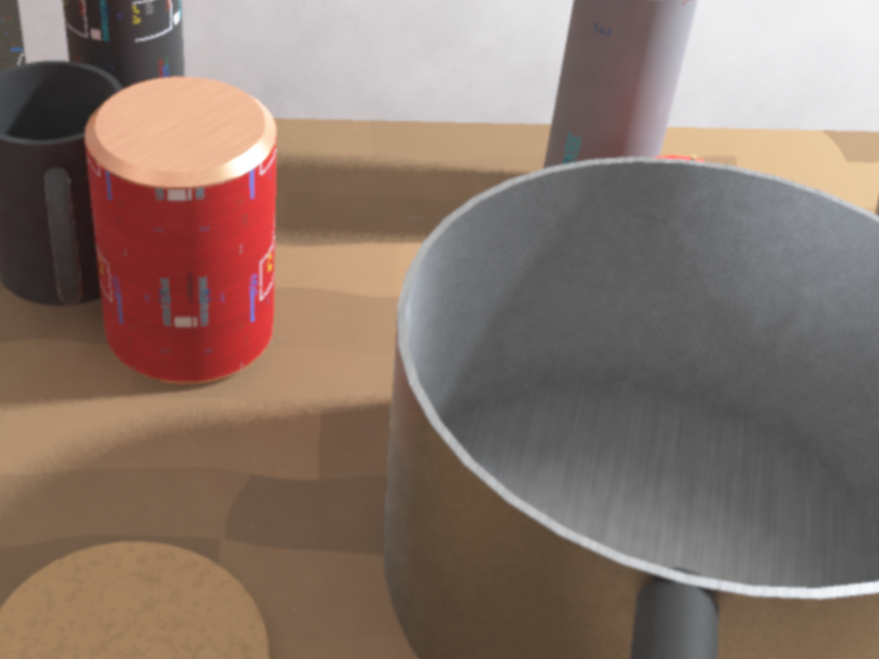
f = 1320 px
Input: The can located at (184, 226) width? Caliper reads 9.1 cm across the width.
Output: The can located at (184, 226) has a width of 9.1 cm.
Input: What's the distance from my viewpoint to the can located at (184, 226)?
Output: The can located at (184, 226) sits 64.3 cm from the camera.
